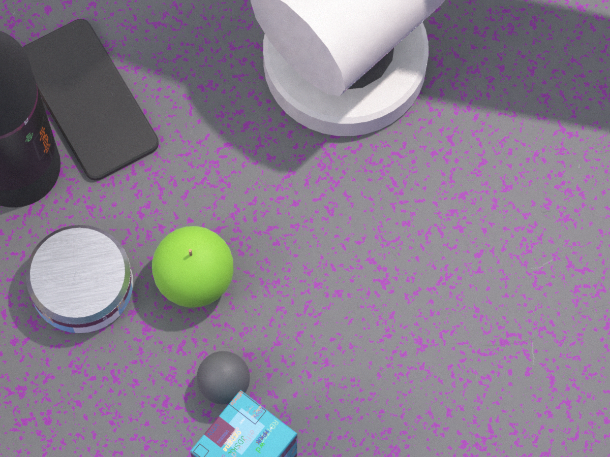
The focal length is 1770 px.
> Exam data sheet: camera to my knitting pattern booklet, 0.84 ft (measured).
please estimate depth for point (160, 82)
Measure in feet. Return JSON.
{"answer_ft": 5}
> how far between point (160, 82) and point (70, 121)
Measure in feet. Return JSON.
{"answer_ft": 0.3}
